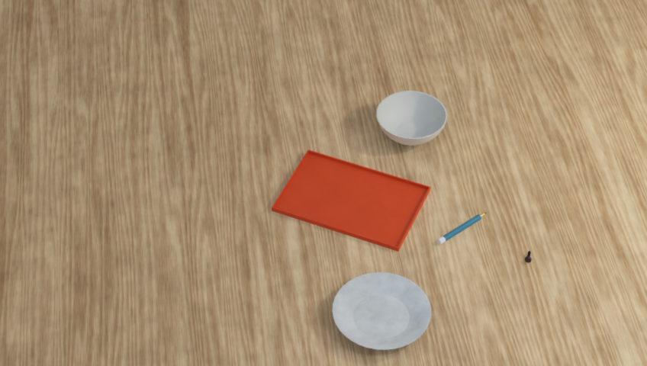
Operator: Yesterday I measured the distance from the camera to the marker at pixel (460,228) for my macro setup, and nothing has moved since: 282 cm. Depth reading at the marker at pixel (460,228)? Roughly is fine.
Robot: 282 cm
